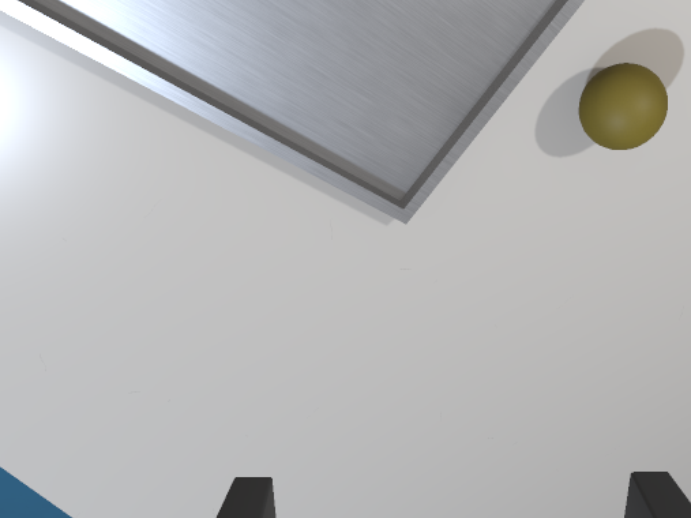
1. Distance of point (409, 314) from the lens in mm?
Its depth is about 396 mm.
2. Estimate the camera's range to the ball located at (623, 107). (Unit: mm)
The depth is 295 mm.
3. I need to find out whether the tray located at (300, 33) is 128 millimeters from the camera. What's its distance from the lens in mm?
Roughly 291 mm.
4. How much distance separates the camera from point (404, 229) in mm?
It's about 360 mm away.
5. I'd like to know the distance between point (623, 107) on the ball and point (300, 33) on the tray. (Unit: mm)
Approximately 145 mm.
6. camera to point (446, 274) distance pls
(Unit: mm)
Depth: 382 mm.
